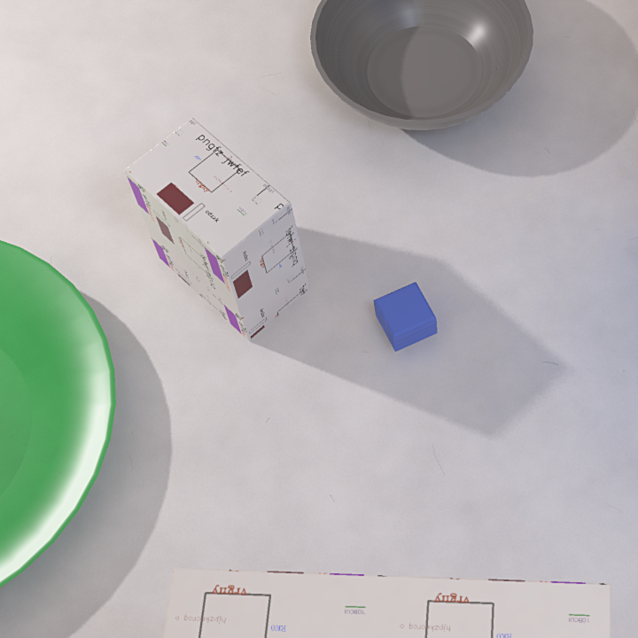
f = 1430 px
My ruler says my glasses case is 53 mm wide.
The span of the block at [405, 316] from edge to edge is 27 mm.
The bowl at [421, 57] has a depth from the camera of 854 mm.
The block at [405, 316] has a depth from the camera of 754 mm.
